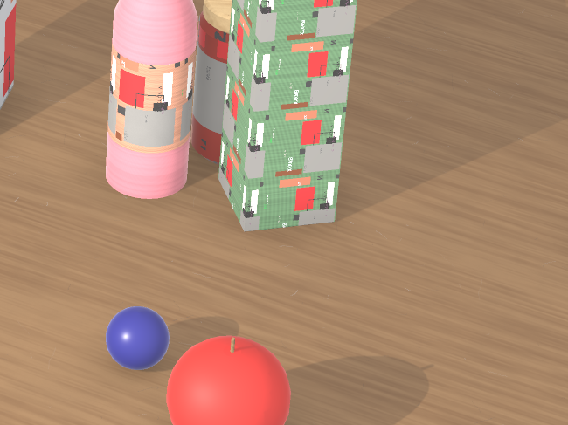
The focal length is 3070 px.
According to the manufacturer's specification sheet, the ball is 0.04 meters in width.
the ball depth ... 1.95 meters
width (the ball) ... 0.04 meters
